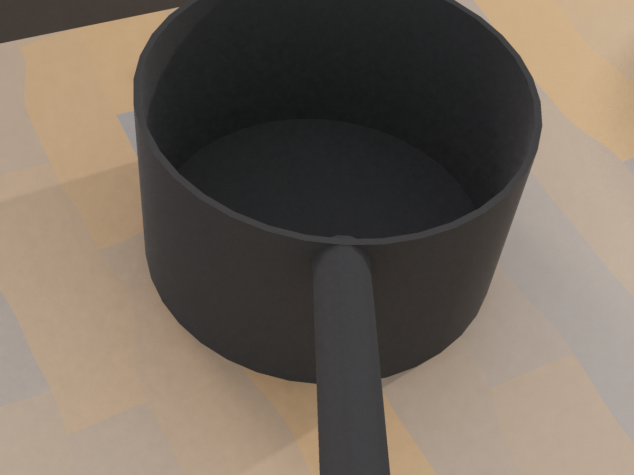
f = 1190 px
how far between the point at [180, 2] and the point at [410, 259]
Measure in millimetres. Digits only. 631
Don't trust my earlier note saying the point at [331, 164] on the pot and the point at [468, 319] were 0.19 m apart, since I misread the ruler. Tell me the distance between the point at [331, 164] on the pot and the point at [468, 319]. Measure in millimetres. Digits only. 114
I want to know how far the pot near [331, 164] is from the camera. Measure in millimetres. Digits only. 595
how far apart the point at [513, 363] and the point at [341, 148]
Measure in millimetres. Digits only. 147
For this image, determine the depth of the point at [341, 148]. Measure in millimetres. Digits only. 603
